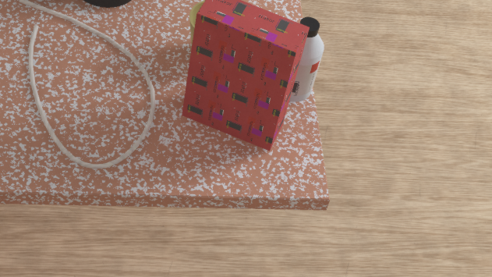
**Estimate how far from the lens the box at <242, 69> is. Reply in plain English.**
1.37 m from the camera.

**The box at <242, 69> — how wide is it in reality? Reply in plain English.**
0.15 m wide.

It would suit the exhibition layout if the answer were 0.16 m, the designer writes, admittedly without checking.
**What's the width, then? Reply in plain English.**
0.15 m

